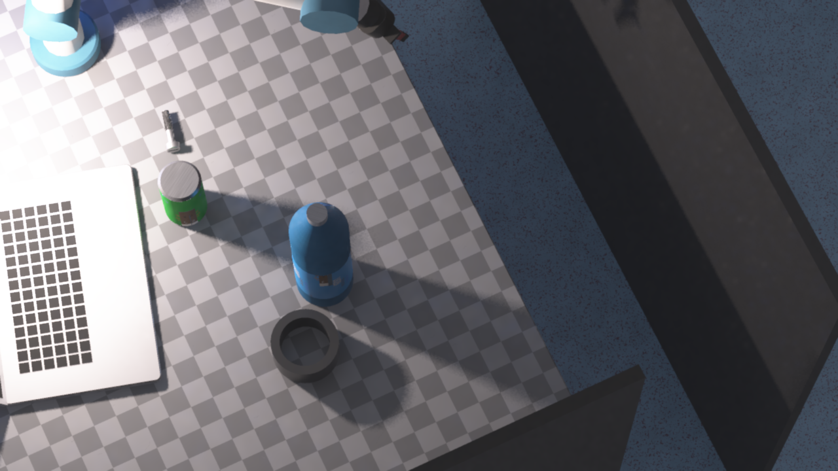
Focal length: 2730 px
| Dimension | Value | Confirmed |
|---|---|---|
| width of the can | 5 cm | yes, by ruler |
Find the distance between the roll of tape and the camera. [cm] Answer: 324
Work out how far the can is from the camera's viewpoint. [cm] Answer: 321
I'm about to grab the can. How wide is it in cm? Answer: 5
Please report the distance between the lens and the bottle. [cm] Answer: 309
